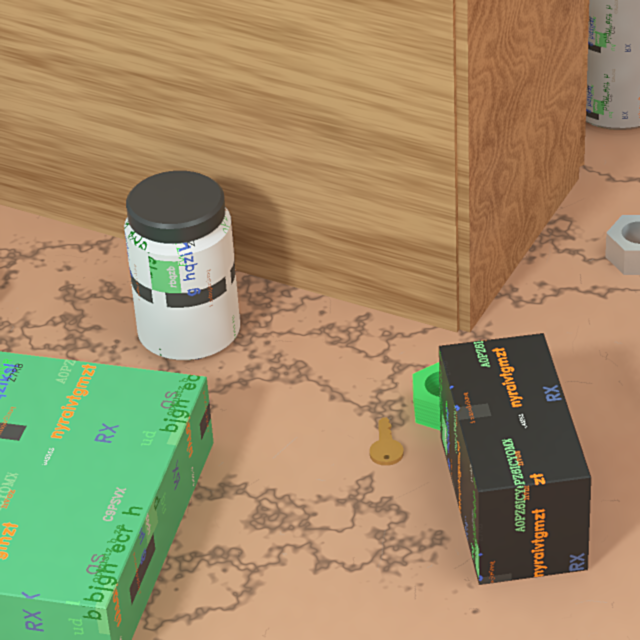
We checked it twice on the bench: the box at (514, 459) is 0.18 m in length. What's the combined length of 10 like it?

1.8 m

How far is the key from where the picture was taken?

1.71 m

